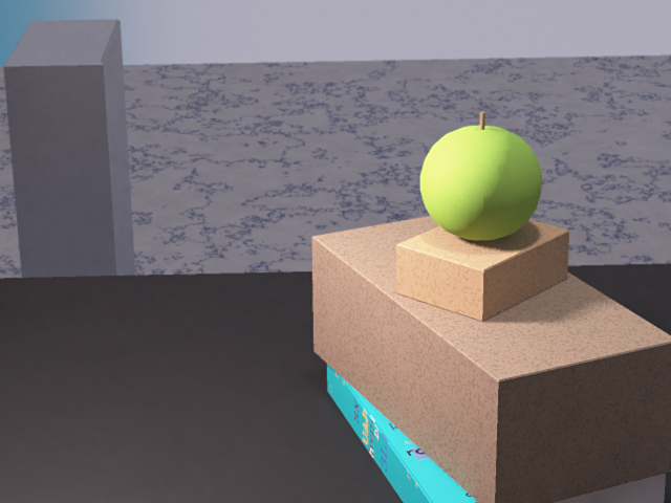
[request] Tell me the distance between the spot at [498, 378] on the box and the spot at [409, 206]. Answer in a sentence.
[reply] I get 114.5 inches.
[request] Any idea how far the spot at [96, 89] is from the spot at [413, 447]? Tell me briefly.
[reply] Close to 47 inches.
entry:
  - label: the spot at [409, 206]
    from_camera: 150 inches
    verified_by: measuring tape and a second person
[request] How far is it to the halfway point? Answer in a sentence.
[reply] It works out to 75 inches.
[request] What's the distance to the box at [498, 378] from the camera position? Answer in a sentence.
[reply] That's 33.5 inches.
